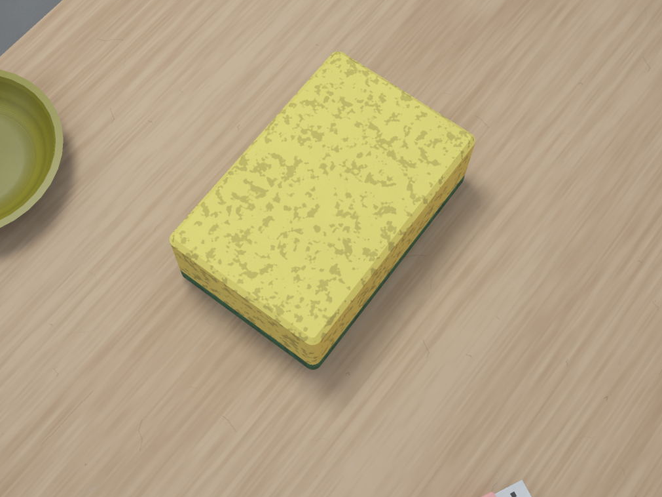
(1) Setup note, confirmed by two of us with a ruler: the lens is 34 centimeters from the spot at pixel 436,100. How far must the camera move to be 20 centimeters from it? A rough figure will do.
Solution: Going by the figure you gave, it's 14 centimeters.
